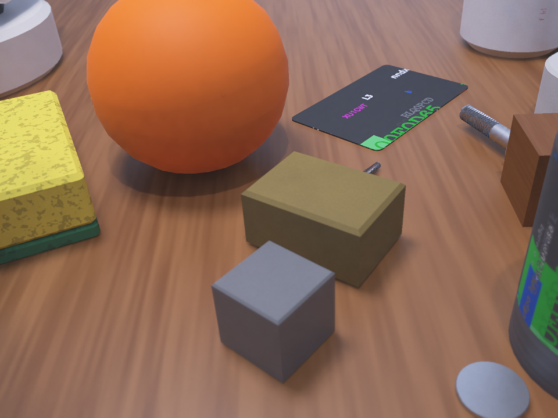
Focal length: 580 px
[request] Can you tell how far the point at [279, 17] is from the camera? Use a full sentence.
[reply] The distance between the lens and the point at [279, 17] is 16.8 inches.
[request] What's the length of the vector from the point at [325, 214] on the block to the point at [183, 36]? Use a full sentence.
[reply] The point at [325, 214] on the block and the point at [183, 36] are 3.2 inches apart.
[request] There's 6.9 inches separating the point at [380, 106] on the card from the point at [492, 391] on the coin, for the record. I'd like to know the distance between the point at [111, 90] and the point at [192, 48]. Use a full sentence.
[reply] Between the point at [111, 90] and the point at [192, 48], the distance is 1.4 inches.
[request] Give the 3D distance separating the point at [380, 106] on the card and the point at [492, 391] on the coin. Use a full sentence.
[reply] As the crow flies, the point at [380, 106] on the card to the point at [492, 391] on the coin is 6.9 inches.
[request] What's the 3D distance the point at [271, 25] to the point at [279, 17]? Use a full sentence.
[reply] Taking depth into account, the point at [271, 25] and the point at [279, 17] are 8 inches apart.
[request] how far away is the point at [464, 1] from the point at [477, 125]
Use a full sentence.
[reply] The direct distance between the point at [477, 125] and the point at [464, 1] works out to 4.9 inches.
